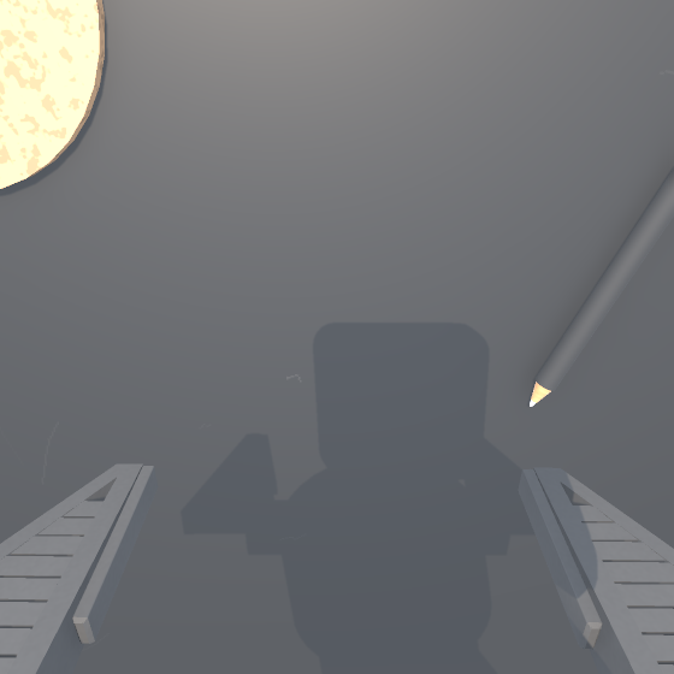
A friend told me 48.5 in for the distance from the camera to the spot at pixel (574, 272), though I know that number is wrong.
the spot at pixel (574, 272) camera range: 6.7 in
